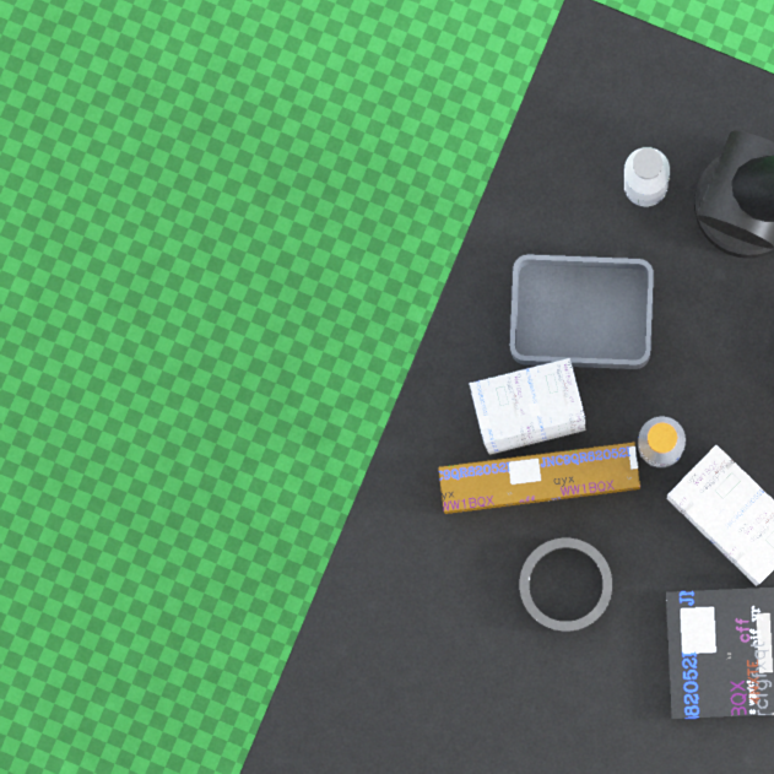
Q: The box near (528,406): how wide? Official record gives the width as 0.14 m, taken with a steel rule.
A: 0.14 m
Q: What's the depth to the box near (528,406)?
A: about 4.66 m
